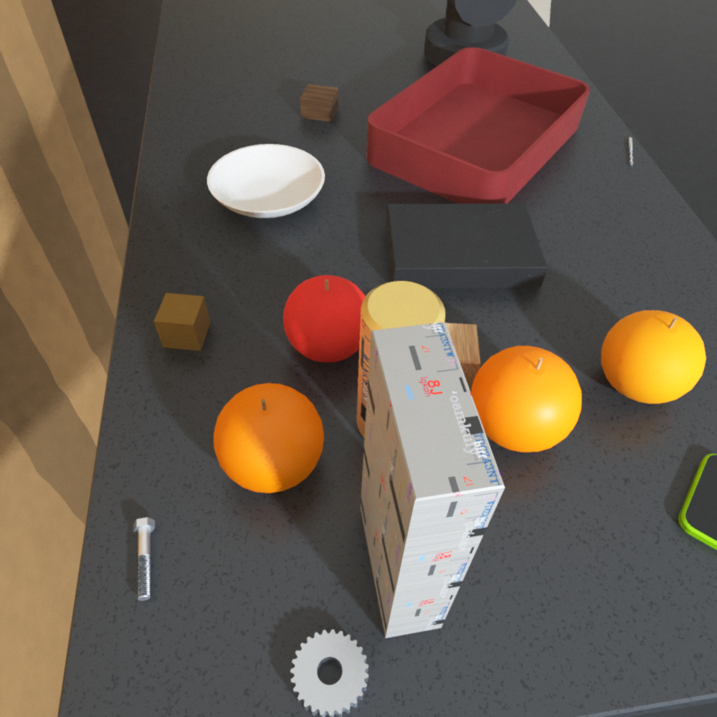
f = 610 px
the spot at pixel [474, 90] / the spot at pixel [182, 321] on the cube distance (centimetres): 54.9
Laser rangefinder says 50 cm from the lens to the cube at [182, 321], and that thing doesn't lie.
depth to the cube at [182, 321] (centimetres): 50
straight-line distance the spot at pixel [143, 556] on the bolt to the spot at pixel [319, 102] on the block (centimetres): 57.3
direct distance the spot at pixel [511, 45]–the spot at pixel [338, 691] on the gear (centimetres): 90.4
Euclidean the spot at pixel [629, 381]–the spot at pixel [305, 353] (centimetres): 25.4
